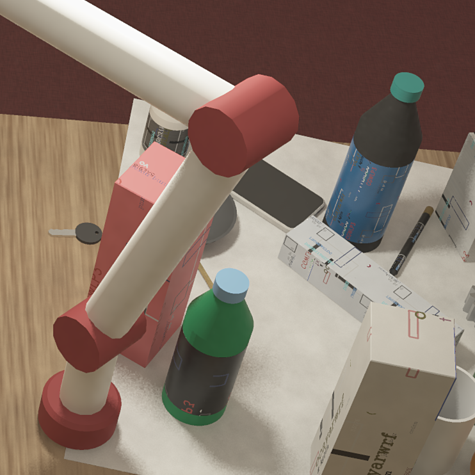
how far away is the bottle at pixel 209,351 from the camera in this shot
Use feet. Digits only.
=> 4.9
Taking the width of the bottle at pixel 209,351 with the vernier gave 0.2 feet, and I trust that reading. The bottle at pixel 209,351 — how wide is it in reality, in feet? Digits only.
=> 0.2
